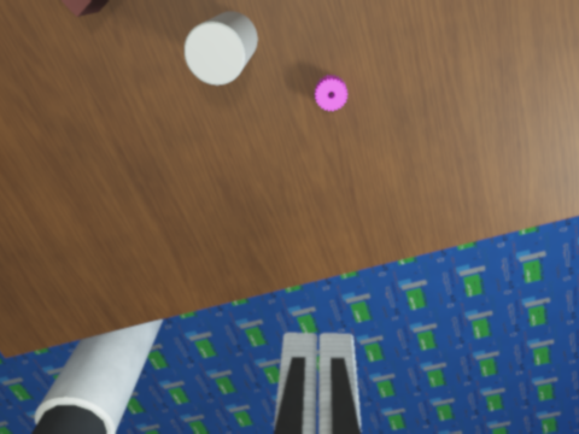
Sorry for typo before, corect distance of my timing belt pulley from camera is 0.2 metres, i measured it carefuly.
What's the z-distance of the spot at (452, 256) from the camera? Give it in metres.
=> 1.312
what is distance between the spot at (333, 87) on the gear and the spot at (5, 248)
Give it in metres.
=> 0.35
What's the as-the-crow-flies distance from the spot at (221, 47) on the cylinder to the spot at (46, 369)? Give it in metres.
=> 1.593
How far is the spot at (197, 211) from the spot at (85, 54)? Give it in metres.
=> 0.157
